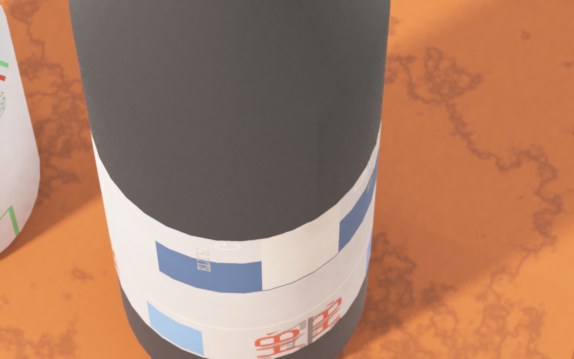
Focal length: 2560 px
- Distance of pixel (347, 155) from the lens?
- 72.9 cm
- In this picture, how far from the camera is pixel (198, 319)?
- 82.3 cm
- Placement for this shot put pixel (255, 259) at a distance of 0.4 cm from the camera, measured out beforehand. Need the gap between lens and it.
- I think there's been a mix-up: it looks like 76.7 cm, not 0.4 cm.
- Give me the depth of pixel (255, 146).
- 68.6 cm
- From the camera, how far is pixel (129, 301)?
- 86.9 cm
